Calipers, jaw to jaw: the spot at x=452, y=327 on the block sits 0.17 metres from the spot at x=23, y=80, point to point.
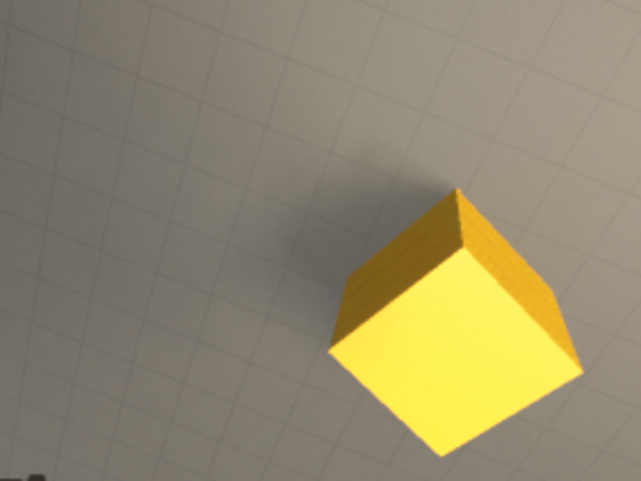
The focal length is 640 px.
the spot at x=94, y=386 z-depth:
0.276 metres
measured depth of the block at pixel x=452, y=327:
0.181 metres
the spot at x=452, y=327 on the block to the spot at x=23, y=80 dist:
0.17 metres
